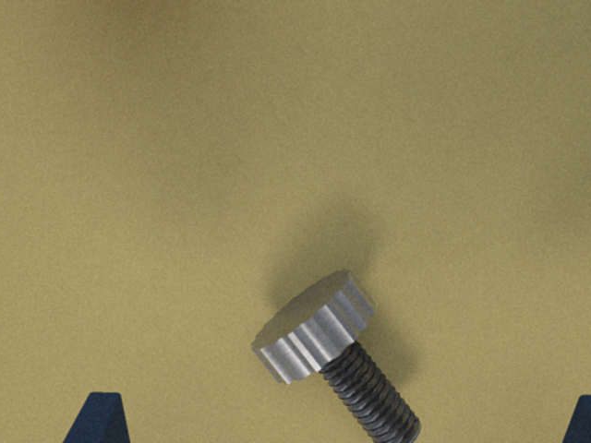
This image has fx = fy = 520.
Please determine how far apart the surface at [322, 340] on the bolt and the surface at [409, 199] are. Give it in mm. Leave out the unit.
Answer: 59
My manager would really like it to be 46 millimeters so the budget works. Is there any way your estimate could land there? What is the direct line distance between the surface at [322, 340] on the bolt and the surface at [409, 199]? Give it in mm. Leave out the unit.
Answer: 59
